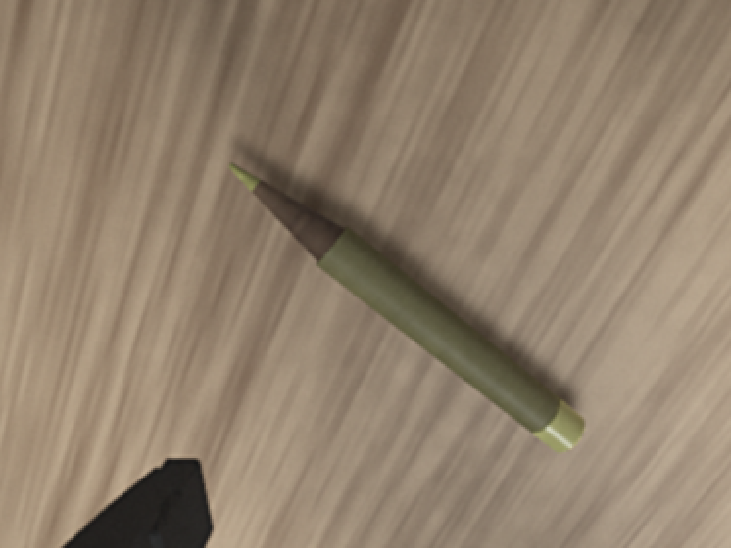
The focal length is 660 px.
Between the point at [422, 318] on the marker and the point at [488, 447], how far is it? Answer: about 2.2 in
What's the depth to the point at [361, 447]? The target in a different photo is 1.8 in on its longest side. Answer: about 8.4 in
